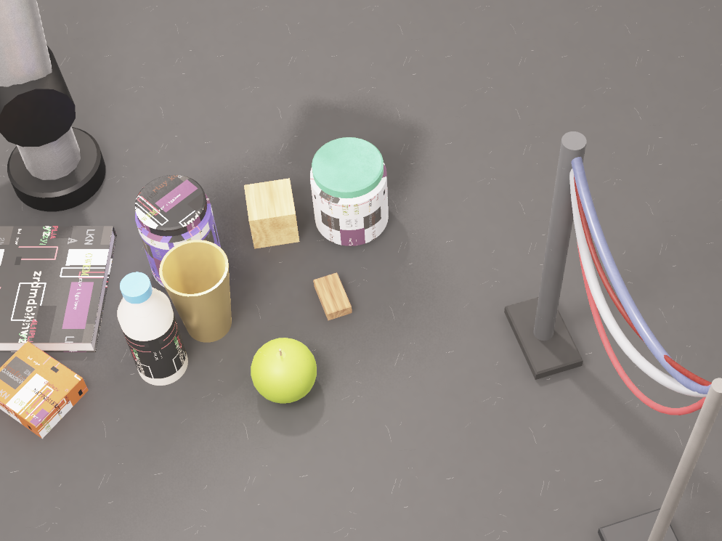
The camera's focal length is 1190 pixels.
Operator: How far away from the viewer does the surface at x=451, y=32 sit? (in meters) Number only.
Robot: 1.59
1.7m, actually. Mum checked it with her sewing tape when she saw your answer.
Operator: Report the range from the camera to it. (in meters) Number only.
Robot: 1.7
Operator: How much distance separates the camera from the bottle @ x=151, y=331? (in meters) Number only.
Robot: 1.29
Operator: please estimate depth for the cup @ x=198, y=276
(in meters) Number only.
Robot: 1.4
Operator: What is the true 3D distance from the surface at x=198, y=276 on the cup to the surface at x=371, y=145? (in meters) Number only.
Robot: 0.26
